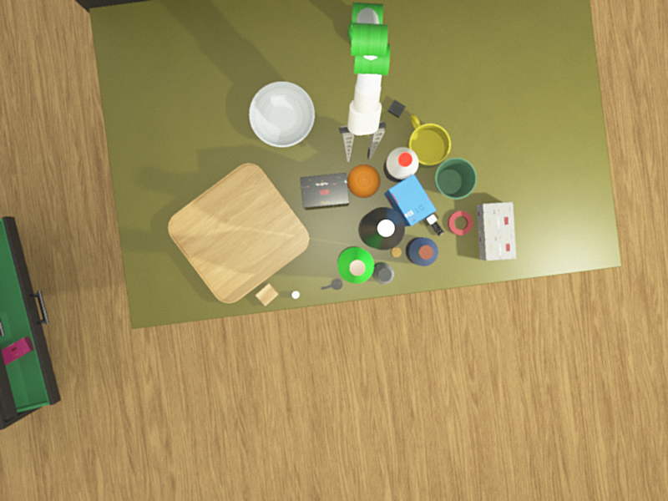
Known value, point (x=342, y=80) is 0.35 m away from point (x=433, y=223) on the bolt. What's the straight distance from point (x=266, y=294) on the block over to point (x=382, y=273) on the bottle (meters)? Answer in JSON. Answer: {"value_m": 0.26}
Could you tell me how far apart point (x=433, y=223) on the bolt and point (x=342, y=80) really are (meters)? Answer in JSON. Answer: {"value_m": 0.35}
